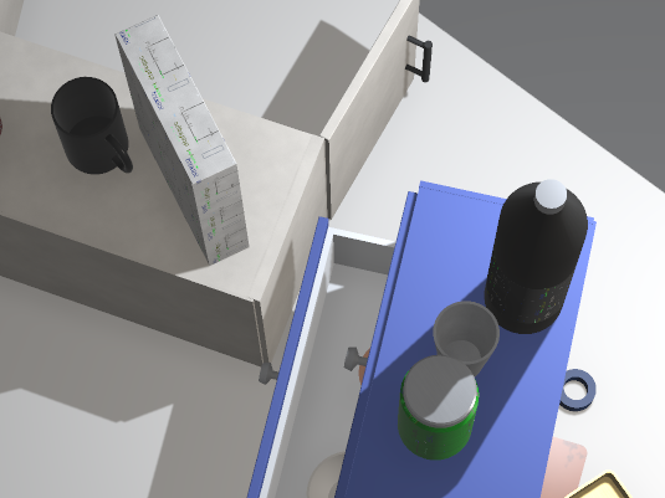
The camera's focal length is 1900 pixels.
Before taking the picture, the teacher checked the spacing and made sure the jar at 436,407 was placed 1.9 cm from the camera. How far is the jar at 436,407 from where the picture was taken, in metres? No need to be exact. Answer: That 1.9 cm doesn't fit this picture. I'd estimate 1.9 meters.
